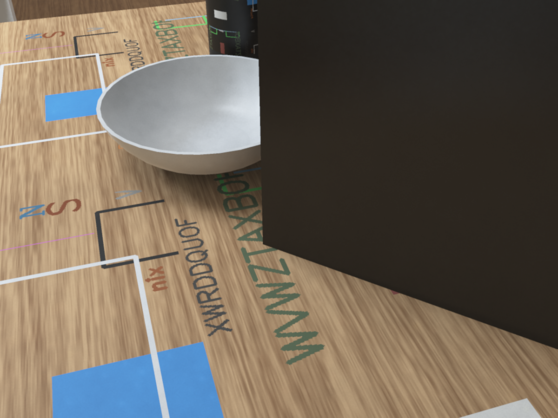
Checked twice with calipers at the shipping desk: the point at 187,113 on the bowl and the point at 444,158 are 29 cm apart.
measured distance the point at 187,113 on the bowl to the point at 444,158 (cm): 29
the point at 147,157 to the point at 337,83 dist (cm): 17
